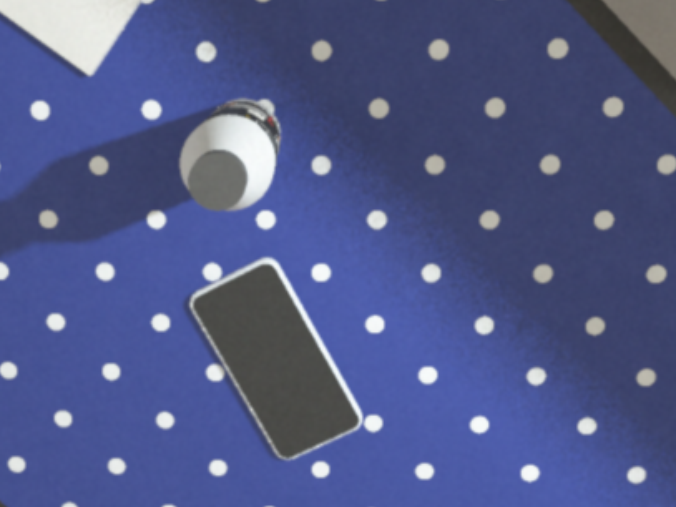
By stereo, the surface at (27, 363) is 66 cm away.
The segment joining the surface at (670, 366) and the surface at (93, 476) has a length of 50 cm.
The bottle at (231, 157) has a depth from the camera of 44 cm.
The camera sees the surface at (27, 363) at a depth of 66 cm.
